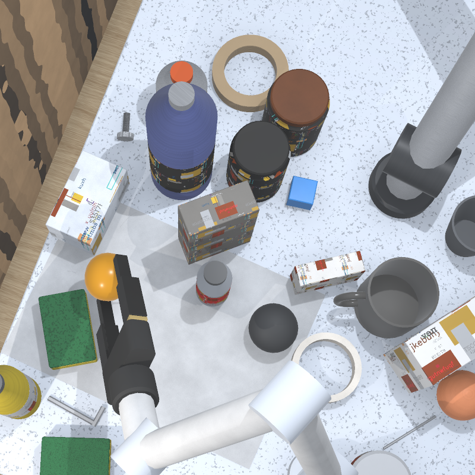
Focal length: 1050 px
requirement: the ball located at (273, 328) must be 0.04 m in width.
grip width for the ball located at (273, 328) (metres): 0.06
